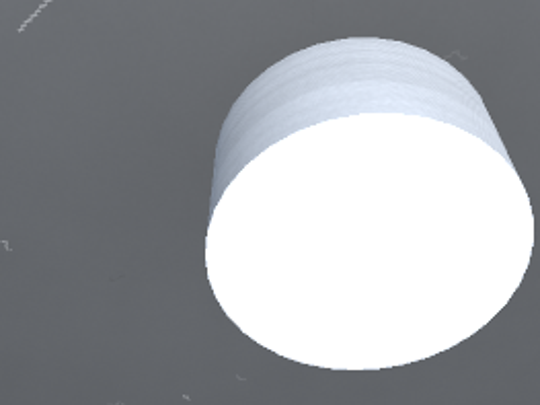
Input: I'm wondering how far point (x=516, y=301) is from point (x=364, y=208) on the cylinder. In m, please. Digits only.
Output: 0.064
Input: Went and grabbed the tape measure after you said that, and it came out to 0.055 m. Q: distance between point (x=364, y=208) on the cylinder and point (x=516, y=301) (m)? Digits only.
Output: 0.055
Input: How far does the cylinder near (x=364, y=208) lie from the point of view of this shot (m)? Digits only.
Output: 0.094
